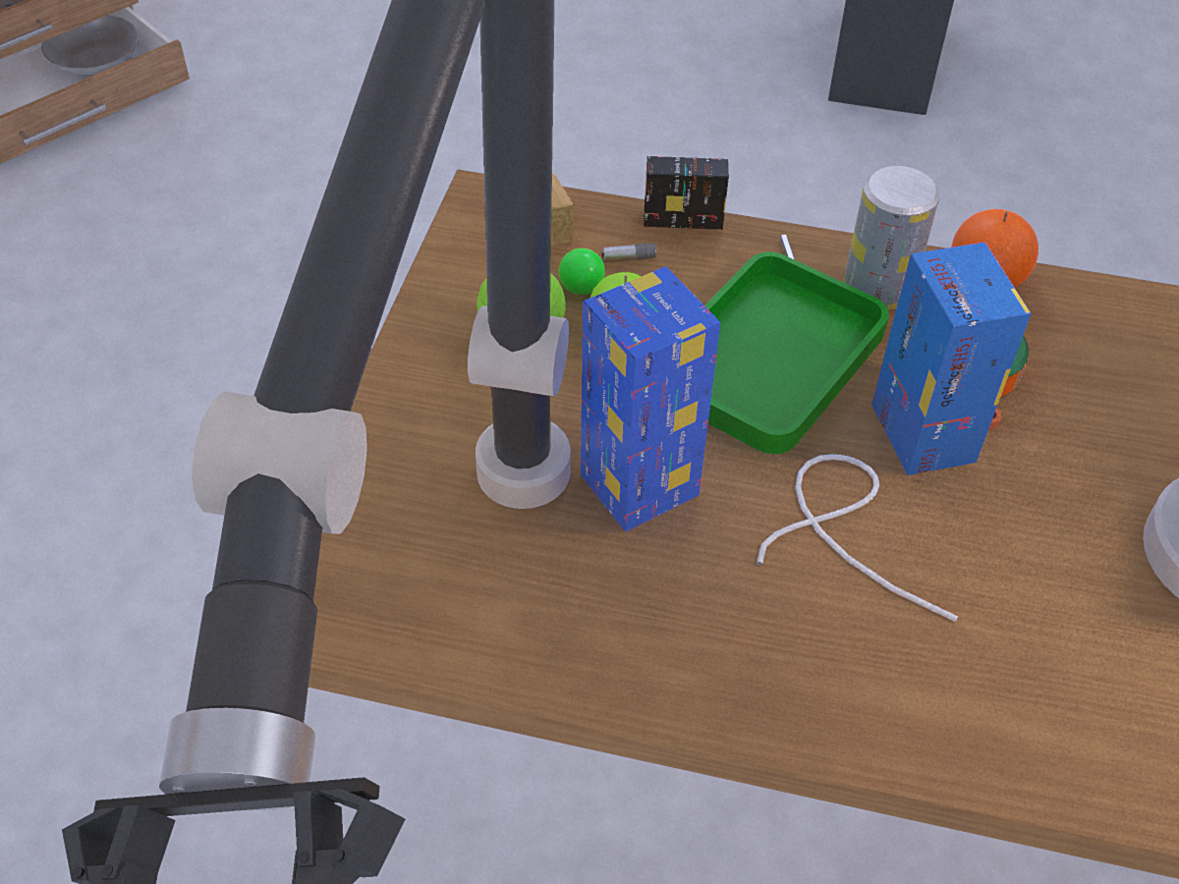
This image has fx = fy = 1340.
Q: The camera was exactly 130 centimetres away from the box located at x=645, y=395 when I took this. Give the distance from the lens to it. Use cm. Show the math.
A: Depth = 130.0 cm (given)
So the depth is 130.0 cm.
